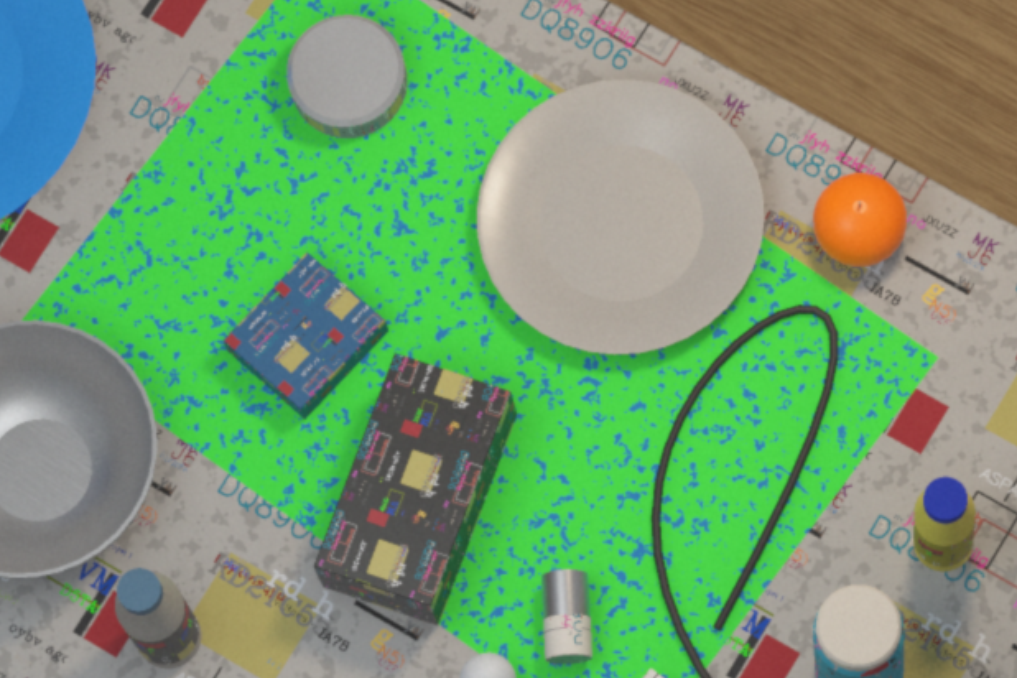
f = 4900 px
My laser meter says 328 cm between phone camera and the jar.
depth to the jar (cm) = 328
